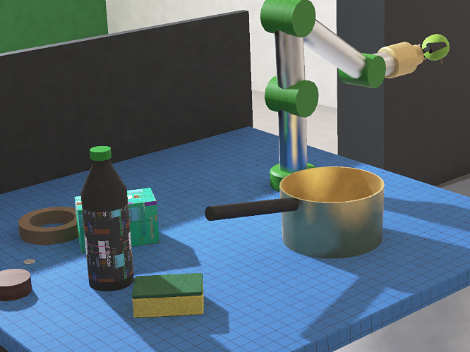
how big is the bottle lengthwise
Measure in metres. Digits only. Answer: 0.22
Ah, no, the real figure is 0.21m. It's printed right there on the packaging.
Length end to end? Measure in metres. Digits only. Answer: 0.21
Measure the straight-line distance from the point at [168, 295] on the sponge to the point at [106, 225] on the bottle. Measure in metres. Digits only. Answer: 0.14
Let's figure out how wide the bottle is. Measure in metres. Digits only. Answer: 0.06
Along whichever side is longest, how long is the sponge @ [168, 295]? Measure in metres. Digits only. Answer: 0.1
